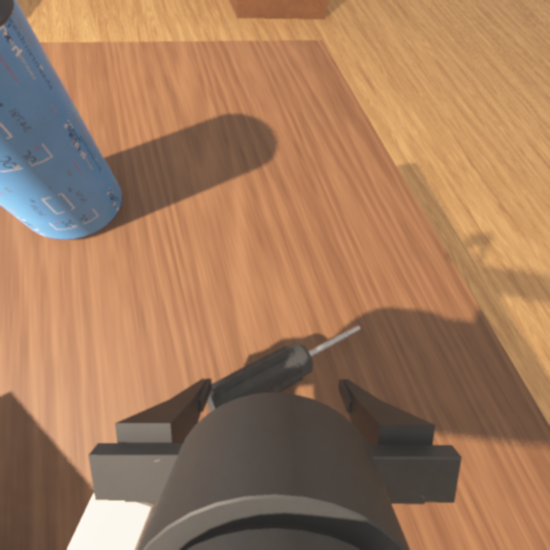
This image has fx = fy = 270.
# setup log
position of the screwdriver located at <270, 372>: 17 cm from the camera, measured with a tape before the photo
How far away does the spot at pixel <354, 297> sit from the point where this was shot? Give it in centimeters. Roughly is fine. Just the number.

23

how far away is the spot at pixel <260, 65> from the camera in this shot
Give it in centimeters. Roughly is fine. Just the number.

32

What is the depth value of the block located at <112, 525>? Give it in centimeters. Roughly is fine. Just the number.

13

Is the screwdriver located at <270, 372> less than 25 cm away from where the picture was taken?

Yes.

